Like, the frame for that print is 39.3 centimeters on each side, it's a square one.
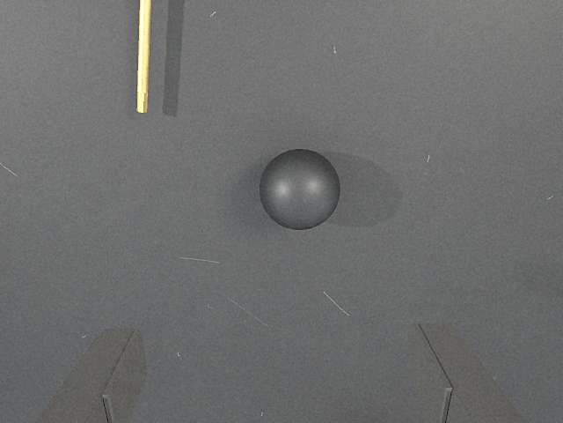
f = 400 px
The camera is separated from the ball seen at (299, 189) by 19.2 centimeters.
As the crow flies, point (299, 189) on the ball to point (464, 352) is 11.6 centimeters.
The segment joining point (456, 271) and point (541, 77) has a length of 12.2 centimeters.
